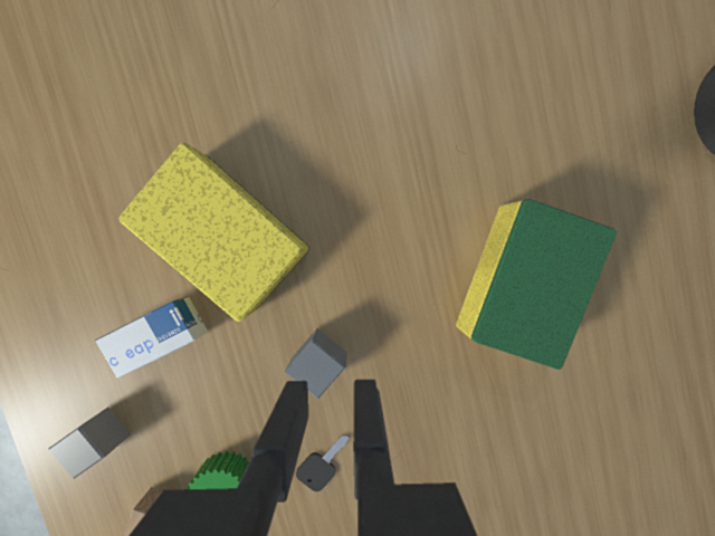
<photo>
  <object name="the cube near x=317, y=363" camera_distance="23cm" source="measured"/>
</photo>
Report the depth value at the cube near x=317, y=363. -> 23cm
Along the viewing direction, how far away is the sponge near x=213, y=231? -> 21.9cm
